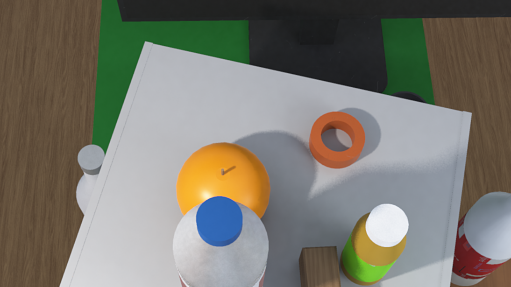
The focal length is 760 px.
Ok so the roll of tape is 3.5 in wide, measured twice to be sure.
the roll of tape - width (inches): 3.5
